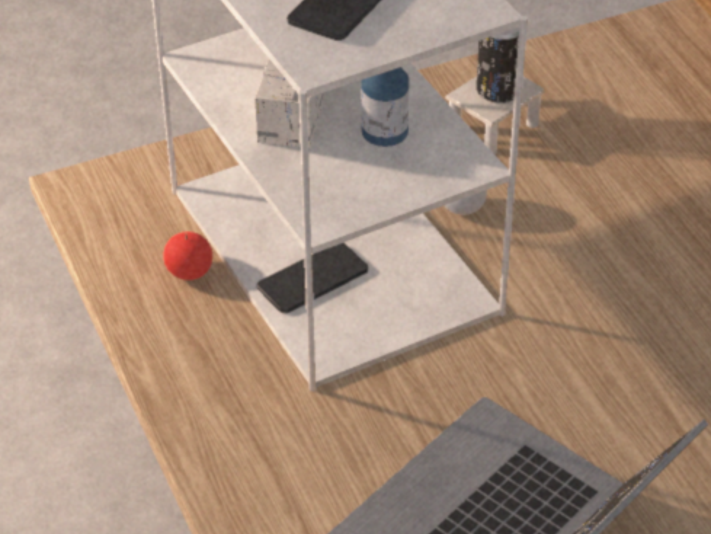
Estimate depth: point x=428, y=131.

Roughly 226 centimeters.

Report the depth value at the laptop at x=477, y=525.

Roughly 210 centimeters.

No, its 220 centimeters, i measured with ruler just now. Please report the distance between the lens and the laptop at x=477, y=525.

220 centimeters.

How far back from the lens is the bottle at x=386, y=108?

Roughly 230 centimeters.

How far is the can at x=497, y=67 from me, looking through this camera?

Roughly 266 centimeters.

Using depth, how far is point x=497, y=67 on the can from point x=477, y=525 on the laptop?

Roughly 77 centimeters.

